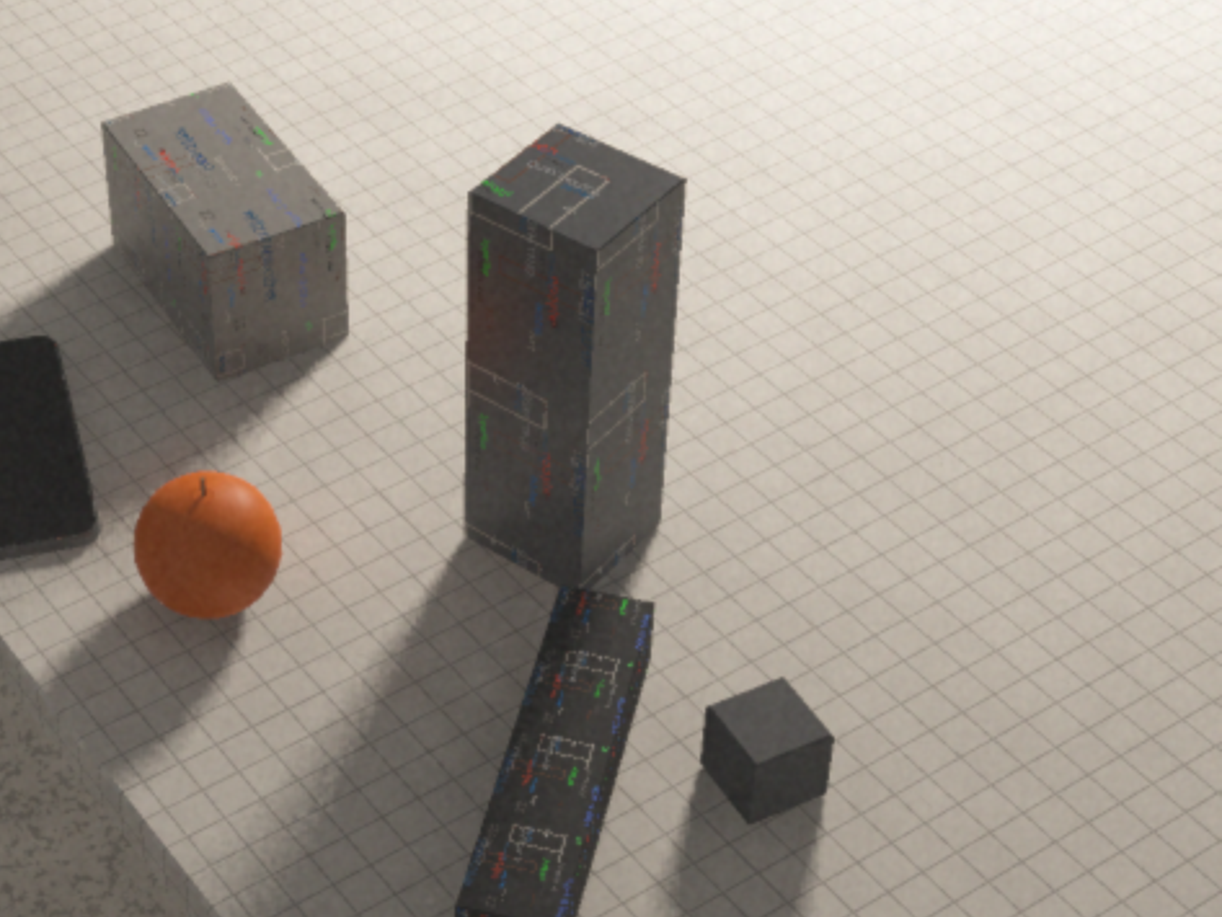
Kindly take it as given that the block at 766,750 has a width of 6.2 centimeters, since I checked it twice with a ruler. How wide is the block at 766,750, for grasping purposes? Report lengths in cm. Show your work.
Physical size: about 6.2 cm (as stated)
No estimate is needed, so the answer is 6.2 cm.
